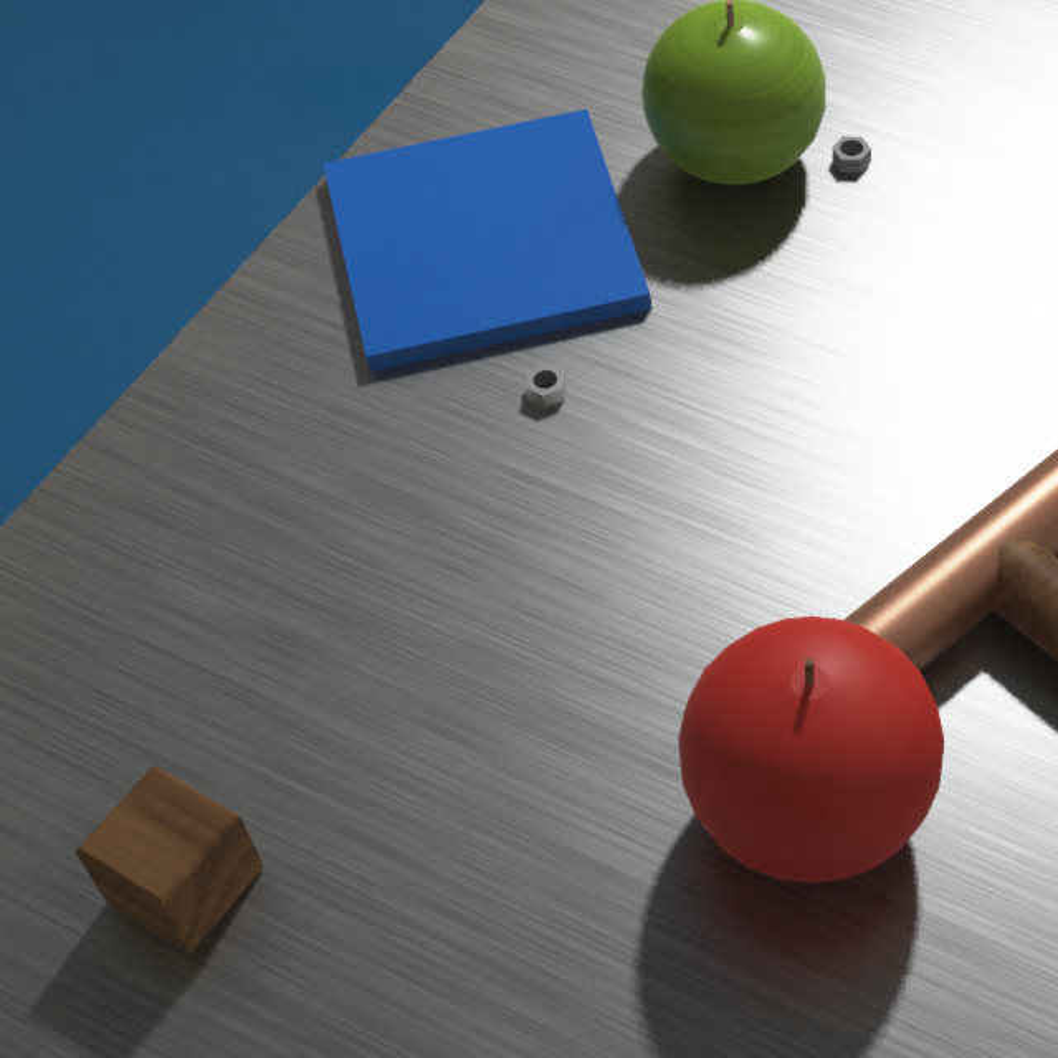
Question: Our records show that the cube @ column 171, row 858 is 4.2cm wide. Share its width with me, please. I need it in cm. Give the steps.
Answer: Physical size ≈ 4.2 cm, as given
No estimate is needed, so the answer is 4.2 cm.
